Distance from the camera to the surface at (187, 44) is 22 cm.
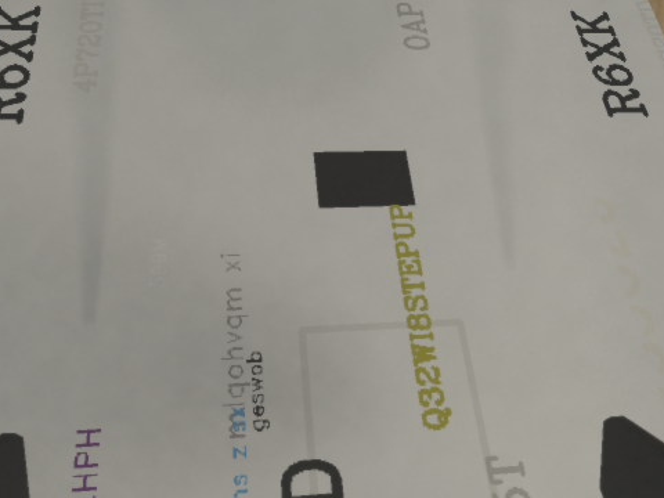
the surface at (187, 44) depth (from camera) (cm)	22
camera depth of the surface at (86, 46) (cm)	21
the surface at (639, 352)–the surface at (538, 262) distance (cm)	4
